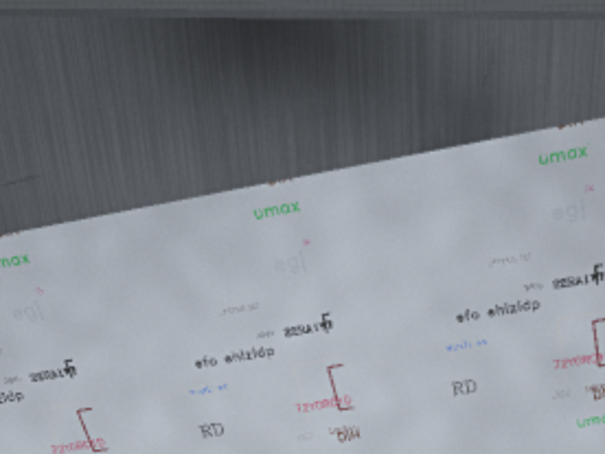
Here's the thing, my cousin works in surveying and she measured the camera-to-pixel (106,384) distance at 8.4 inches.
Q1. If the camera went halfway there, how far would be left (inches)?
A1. 4.2 inches

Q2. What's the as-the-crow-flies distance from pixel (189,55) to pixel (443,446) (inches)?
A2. about 5.3 inches

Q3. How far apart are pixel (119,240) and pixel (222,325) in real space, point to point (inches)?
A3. about 1.5 inches

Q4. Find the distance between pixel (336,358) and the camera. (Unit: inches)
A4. about 7.6 inches

